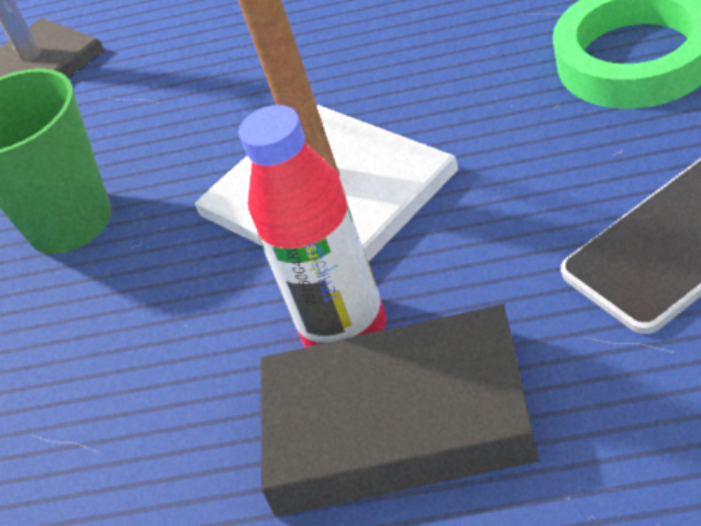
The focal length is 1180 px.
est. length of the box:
0.134 m
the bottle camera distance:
0.591 m
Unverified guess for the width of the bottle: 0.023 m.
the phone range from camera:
0.655 m
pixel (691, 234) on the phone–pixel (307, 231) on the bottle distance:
0.218 m
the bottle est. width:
0.048 m
